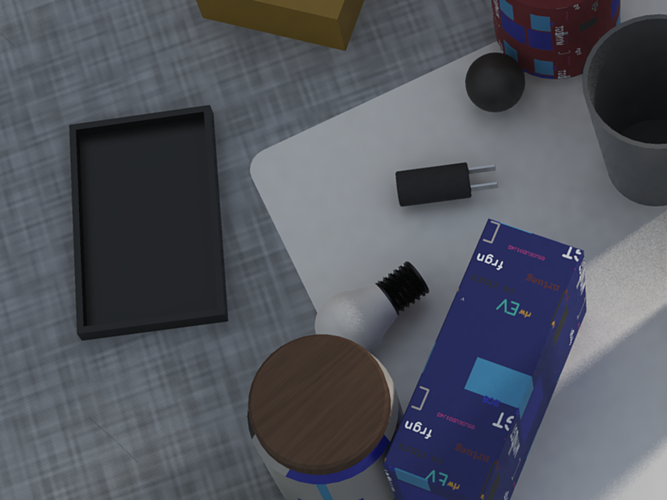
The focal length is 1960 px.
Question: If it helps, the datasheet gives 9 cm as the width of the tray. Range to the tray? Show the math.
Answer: True span: about 9.0 cm, as given
Endpoints: (72, 227), (220, 217)
Apparent span = sqrt((220 - 72)^2 + (227 - 217)^2) = 148 px
Depth = focal length * true span / apparent span = 1960 * 9.0 / 148 = 119.2 cm
